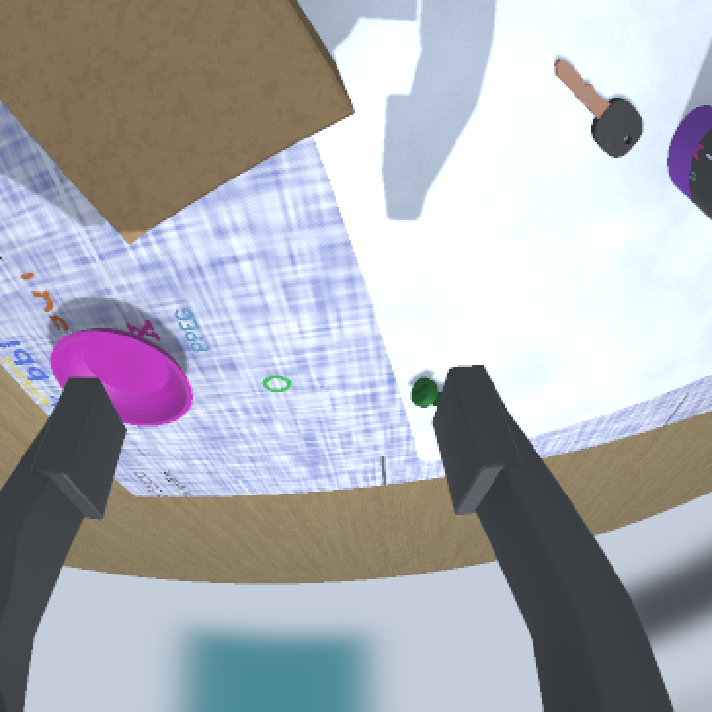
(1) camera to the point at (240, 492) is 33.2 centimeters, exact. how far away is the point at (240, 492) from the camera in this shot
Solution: 33.2 centimeters
